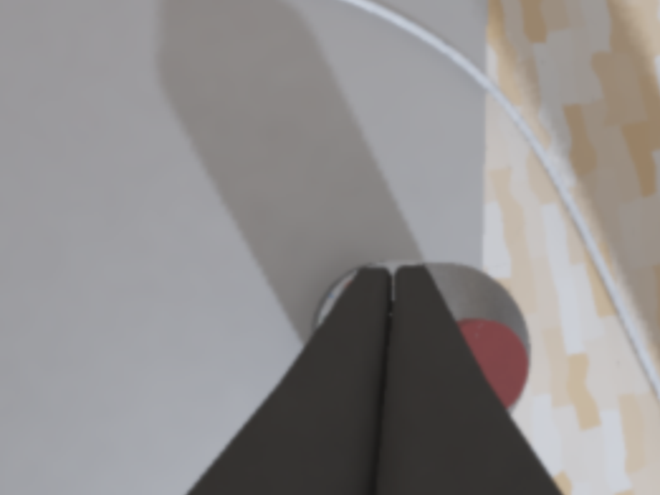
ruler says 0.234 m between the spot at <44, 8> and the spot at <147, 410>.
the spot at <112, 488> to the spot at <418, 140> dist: 0.263 m
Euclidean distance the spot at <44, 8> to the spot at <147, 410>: 0.234 m
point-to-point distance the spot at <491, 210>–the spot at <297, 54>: 0.157 m
